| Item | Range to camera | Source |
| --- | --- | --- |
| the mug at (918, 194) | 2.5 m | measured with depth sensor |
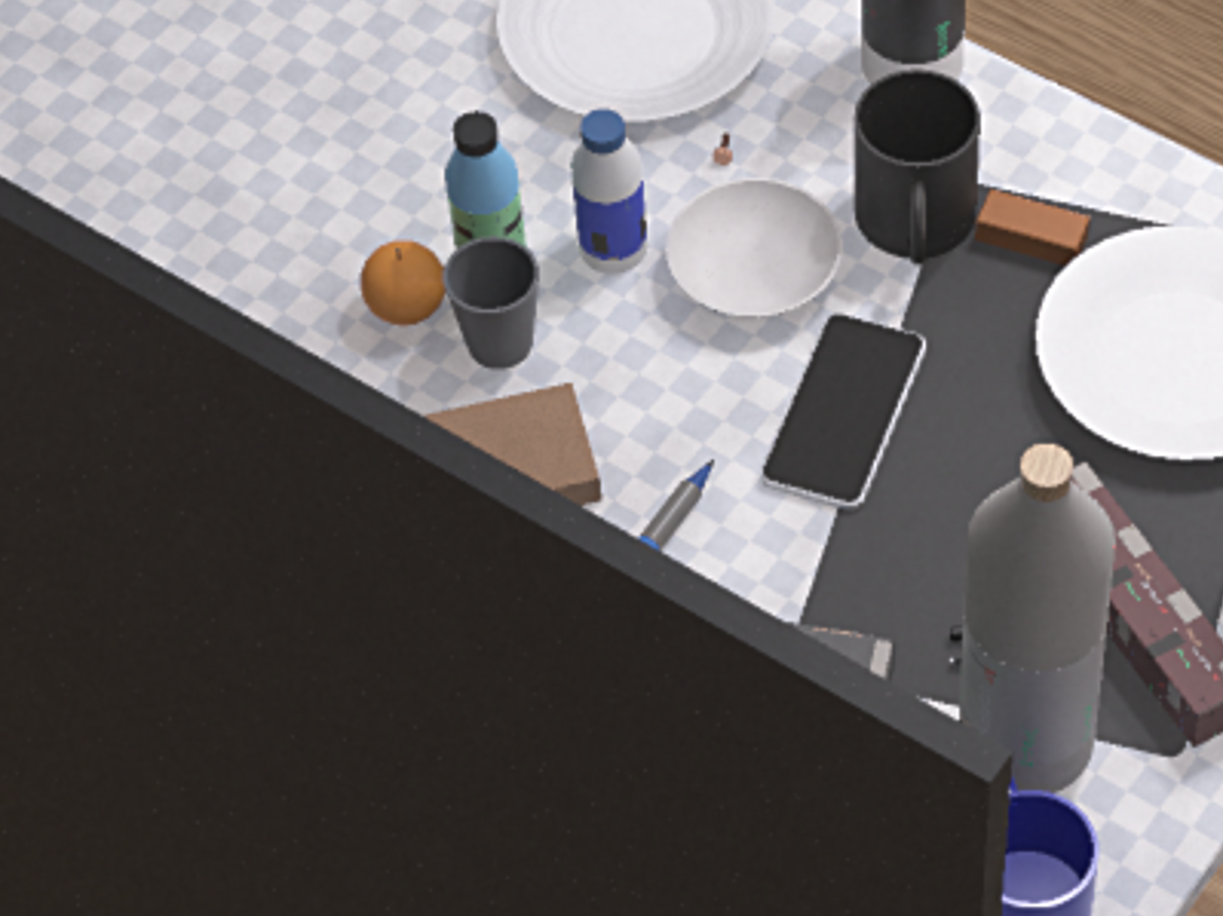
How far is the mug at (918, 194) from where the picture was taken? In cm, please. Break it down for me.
Distance from the camera ≈ 250.0 cm (given)
Answer: 250.0 cm
